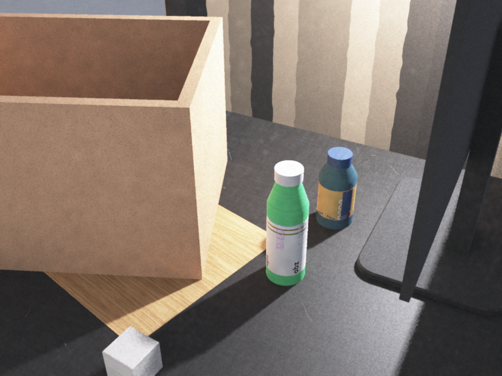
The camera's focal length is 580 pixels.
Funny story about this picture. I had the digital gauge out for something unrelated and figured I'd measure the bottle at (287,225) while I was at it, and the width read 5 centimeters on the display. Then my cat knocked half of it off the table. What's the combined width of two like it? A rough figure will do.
Going by the figure you gave, it's 10 centimeters.
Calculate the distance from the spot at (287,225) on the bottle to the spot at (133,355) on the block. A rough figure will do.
I get 23 centimeters.
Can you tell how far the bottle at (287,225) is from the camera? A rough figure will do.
71 centimeters.
